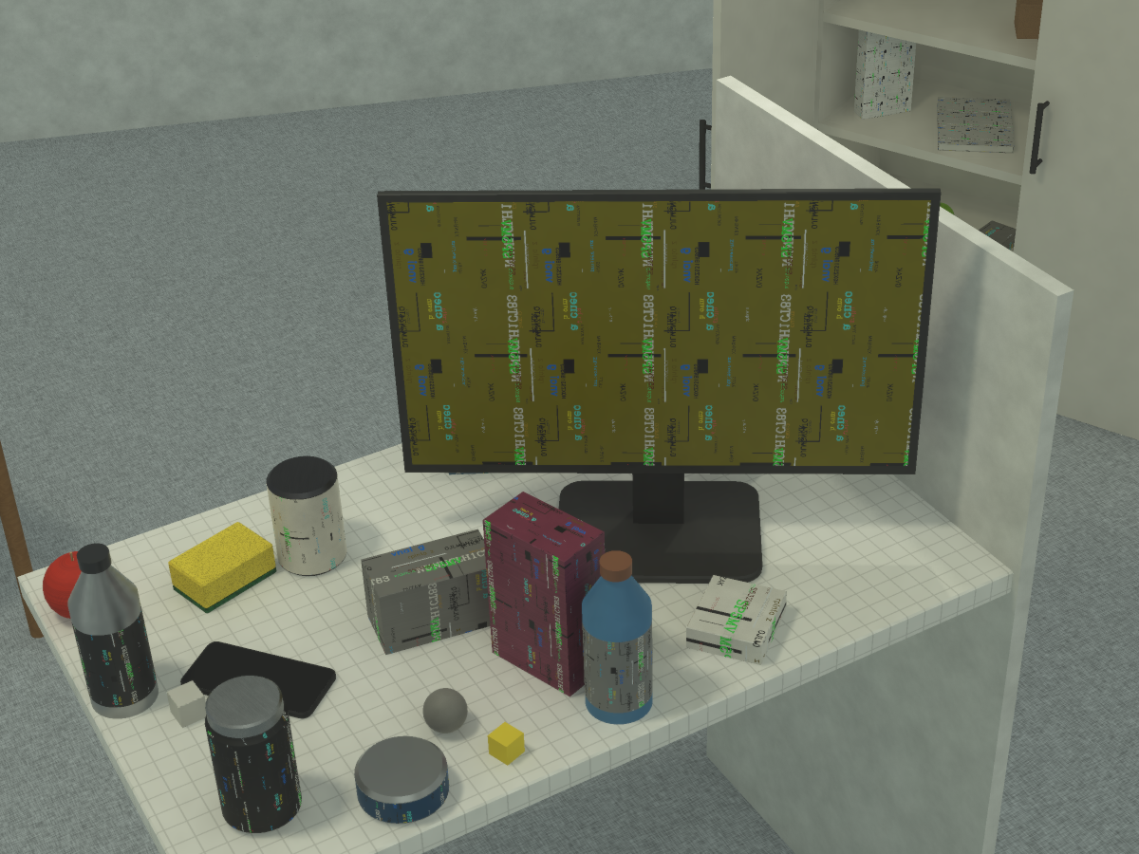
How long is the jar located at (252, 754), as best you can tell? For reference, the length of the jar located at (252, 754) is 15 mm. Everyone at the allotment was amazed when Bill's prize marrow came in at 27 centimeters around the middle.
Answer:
Roughly 15 centimeters. The 15 mm figure must have the wrong number or unit.
